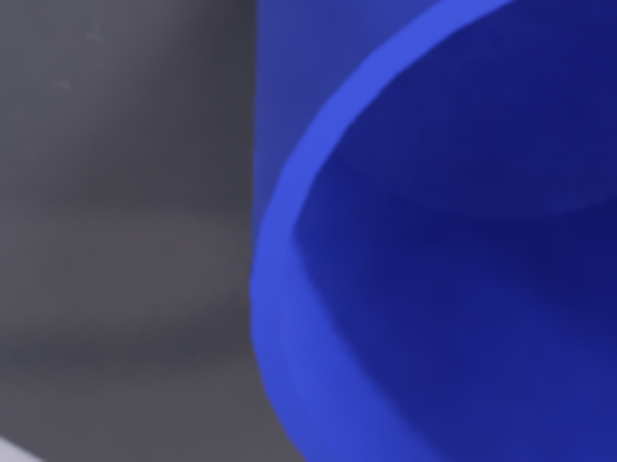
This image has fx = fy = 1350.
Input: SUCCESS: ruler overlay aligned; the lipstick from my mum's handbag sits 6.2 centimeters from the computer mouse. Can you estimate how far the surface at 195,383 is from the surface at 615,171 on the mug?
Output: ~8.2 centimeters.
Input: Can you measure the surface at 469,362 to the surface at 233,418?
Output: ~7.3 centimeters.
